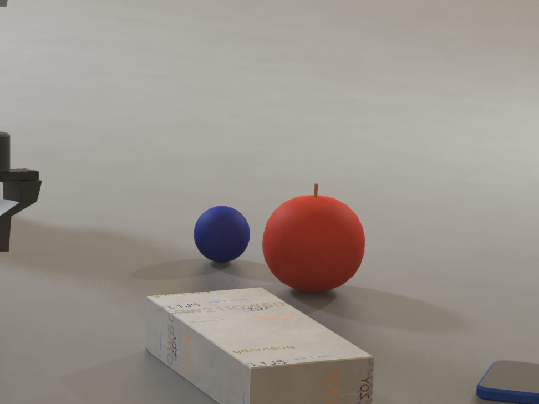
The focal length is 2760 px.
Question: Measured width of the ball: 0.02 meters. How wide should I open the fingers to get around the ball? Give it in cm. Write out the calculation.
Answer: Real size ≈ 2.0 cm, as given
Answer: 2.0 cm
